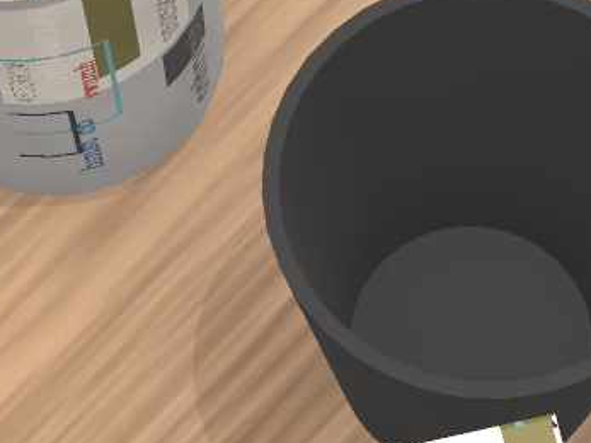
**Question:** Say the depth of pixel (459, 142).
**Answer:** approx. 23.2 inches

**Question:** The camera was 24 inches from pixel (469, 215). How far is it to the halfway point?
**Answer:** 12 inches

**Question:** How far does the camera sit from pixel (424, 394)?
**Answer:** approx. 20.2 inches

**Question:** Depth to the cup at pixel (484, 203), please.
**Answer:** approx. 23.8 inches

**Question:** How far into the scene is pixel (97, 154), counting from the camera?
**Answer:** approx. 23.6 inches

